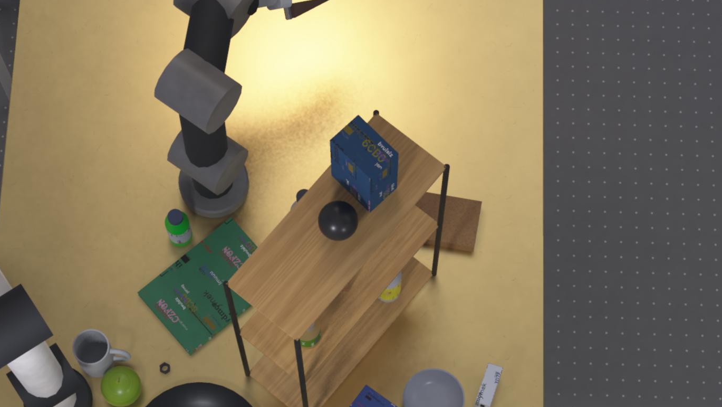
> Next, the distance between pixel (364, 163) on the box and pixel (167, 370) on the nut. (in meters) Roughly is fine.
Looks like 0.9 m.
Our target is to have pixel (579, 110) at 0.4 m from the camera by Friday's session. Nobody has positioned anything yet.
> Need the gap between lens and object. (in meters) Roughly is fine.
That's 4.8 m.
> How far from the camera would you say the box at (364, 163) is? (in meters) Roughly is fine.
Estimated at 3 m.
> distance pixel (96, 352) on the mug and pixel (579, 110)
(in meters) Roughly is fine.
Just about 1.6 m.
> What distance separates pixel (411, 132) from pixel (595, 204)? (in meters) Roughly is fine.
About 1 m apart.
